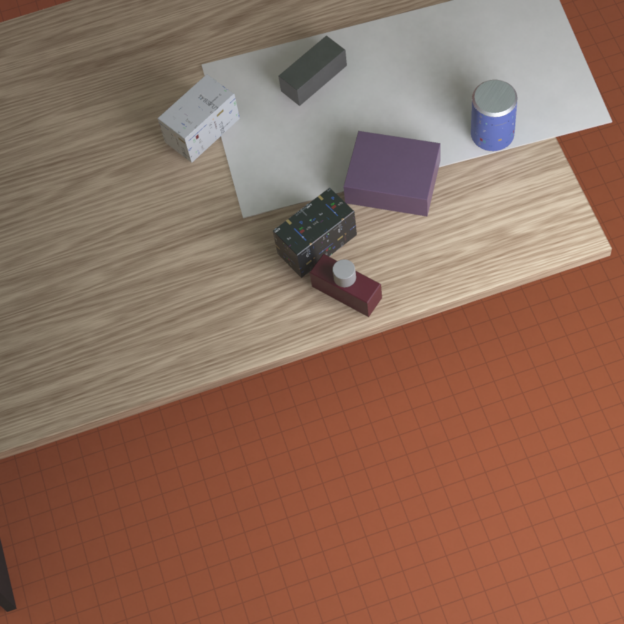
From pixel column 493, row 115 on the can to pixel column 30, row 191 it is 3 ft.
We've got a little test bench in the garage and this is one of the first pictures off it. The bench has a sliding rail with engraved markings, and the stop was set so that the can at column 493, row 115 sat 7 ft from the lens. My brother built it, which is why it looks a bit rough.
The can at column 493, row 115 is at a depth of 7 ft.
